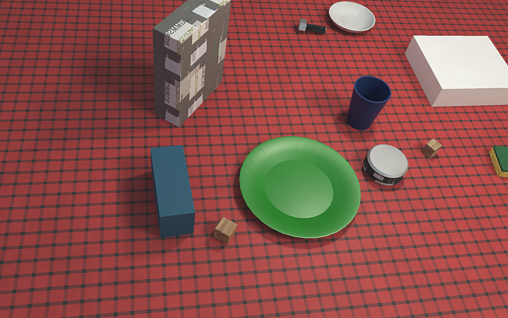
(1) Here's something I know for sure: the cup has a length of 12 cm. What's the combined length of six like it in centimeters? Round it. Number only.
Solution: 72
